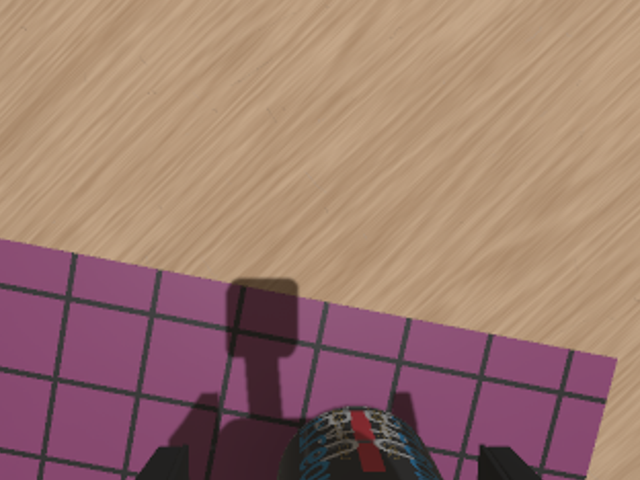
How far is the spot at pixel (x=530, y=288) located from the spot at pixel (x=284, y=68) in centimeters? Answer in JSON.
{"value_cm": 15}
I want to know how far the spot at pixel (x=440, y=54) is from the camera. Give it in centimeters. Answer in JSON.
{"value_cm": 22.6}
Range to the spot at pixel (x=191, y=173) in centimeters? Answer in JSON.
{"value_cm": 22.5}
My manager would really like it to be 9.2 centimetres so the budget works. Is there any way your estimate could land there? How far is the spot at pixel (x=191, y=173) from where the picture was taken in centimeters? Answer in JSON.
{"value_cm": 22.5}
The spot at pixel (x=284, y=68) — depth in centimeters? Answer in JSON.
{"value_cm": 22.3}
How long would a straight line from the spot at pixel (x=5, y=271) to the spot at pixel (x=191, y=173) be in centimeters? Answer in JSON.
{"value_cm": 9.7}
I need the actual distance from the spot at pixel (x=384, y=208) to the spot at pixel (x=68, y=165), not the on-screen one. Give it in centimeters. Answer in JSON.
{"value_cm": 14.4}
